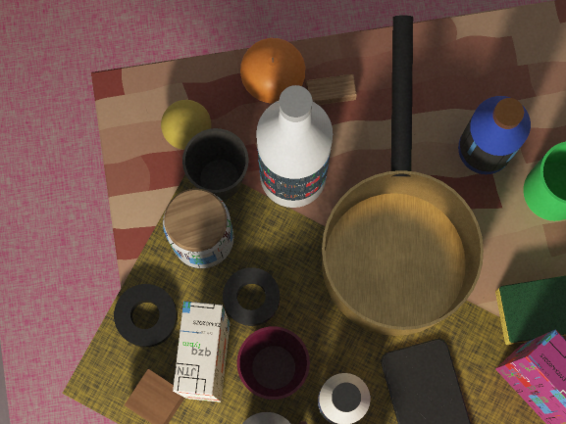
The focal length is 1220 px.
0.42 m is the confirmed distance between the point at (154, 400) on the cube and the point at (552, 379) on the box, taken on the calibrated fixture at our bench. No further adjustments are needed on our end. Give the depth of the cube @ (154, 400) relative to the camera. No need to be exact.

approximately 1.31 m

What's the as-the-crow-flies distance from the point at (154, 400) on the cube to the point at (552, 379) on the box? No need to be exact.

0.42 m

